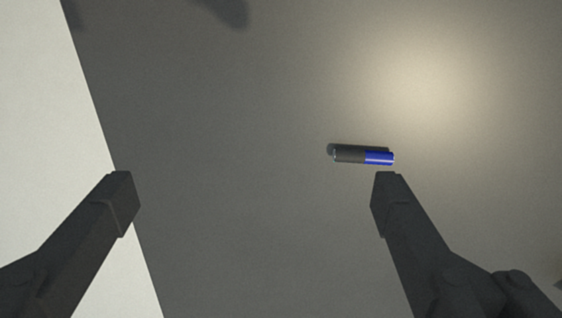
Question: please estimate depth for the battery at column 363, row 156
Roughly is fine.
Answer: 23 centimetres

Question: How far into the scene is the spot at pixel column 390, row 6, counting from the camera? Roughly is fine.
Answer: 19 centimetres

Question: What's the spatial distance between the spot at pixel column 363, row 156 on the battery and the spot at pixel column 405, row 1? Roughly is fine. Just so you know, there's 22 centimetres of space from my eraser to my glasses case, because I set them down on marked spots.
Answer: 10 centimetres

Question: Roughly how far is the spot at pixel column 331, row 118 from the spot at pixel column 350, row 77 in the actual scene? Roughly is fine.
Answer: 3 centimetres

